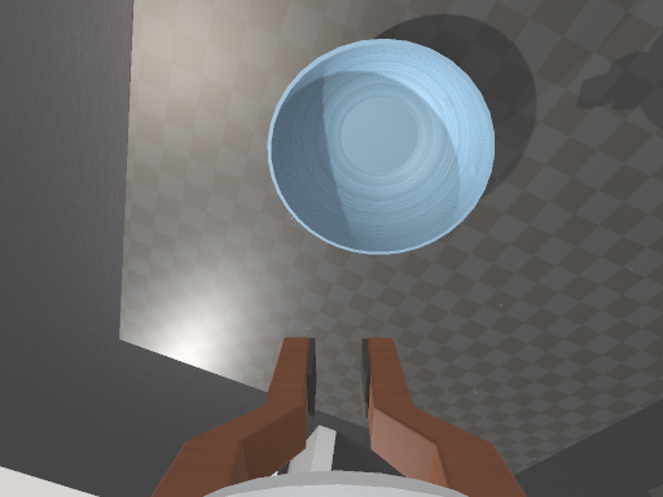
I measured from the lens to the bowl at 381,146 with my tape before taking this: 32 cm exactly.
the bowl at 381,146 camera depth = 32 cm
